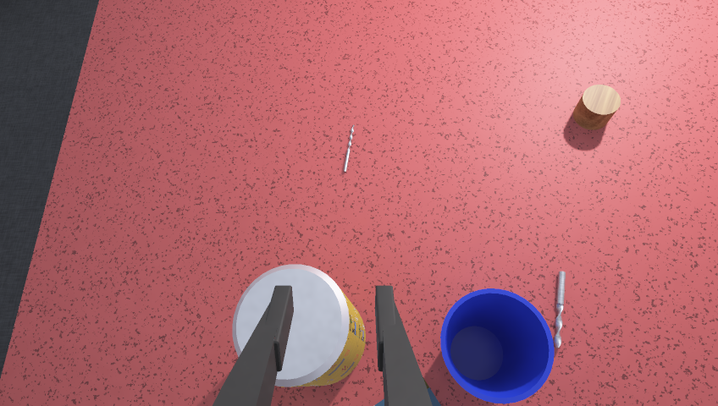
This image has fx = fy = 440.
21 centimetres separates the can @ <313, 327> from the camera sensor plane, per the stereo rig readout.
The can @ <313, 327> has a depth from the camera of 21 centimetres.
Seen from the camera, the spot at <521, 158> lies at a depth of 32.3 centimetres.
